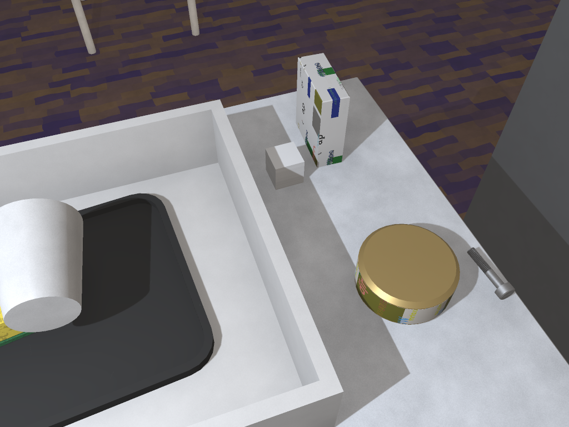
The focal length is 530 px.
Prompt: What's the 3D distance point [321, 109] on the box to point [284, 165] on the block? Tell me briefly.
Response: They're about 6 cm apart.

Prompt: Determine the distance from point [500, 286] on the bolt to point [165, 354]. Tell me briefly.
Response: I'd say 29 cm.

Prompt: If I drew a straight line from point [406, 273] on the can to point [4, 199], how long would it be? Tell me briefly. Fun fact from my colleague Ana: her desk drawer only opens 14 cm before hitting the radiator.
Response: It's about 37 cm.

